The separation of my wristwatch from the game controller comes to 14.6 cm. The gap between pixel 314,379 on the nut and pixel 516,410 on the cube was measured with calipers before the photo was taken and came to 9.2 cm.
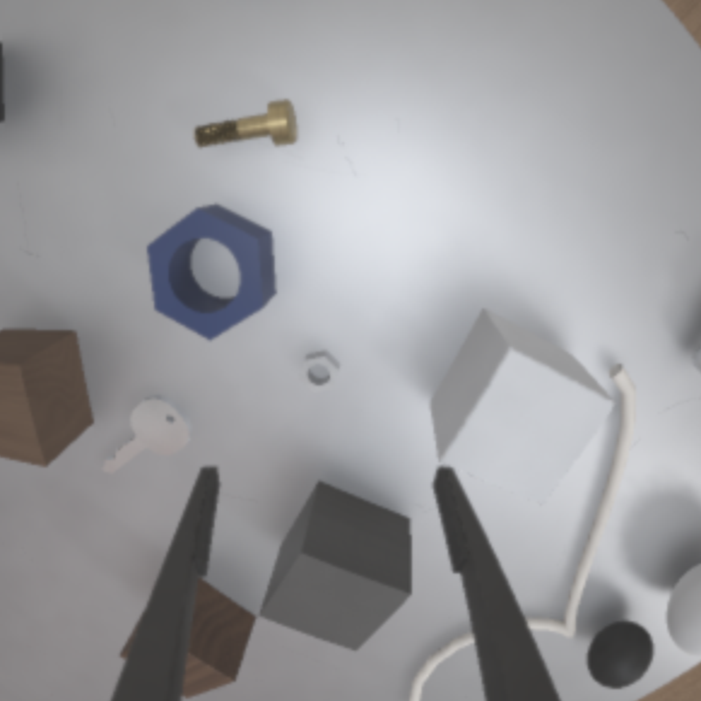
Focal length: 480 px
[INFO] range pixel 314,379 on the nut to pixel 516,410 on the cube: 9.2 cm
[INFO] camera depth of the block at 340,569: 19.1 cm
